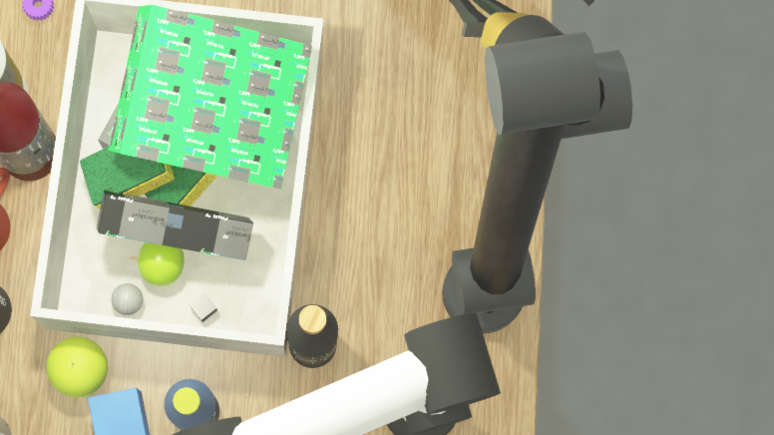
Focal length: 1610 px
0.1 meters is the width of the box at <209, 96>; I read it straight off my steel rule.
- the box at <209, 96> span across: 0.1 meters.
